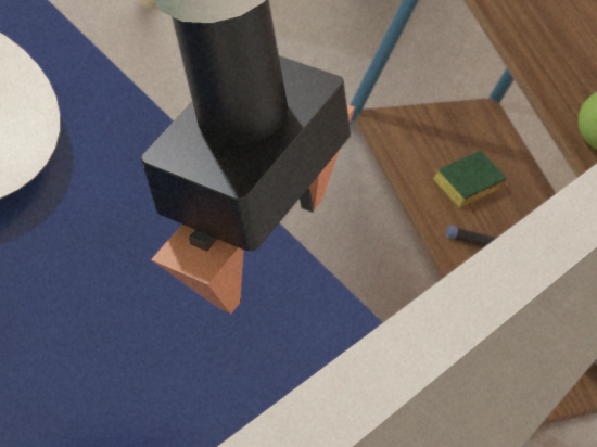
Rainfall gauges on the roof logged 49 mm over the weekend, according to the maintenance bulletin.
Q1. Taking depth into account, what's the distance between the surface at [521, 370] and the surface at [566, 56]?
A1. They're about 1286 mm apart.

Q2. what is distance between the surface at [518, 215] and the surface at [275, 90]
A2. That's roughly 1435 mm.

